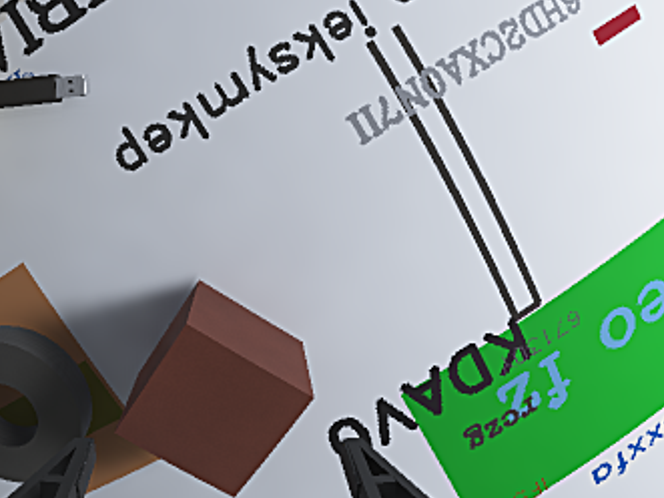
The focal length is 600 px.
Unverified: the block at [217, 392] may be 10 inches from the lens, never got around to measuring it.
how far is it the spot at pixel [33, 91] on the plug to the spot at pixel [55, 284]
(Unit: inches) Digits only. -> 3
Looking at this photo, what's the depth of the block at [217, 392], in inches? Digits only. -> 8
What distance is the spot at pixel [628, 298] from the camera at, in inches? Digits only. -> 11
